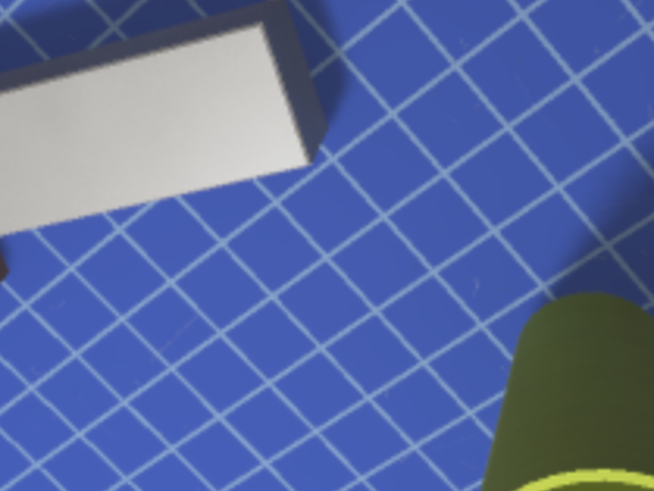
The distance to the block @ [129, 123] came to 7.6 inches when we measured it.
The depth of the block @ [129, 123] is 7.6 inches.
